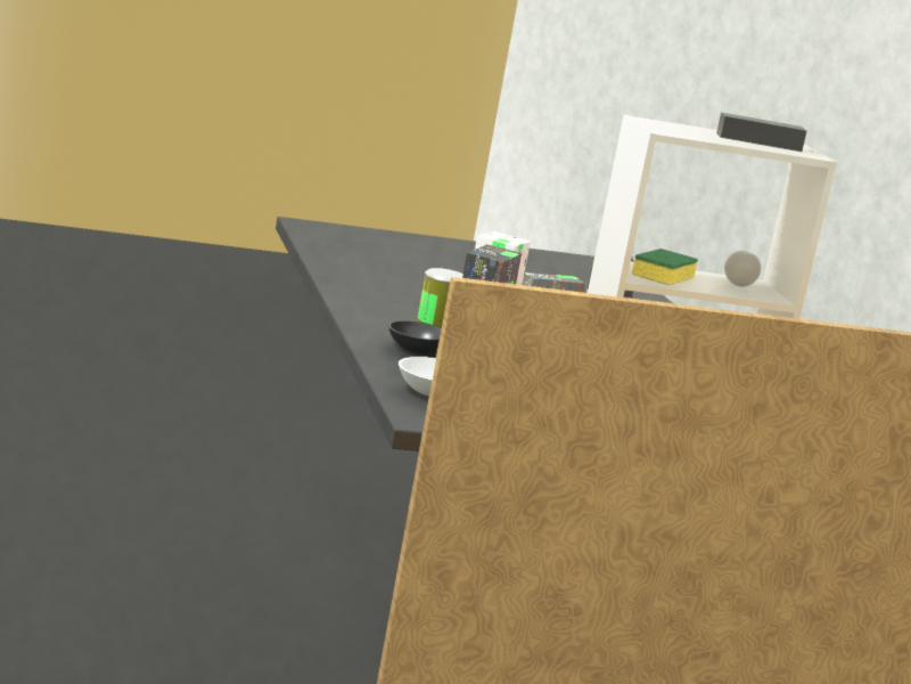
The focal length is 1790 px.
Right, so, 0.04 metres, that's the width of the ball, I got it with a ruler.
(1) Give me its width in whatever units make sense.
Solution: 0.04 metres.
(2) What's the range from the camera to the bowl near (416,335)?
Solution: 2.25 metres.
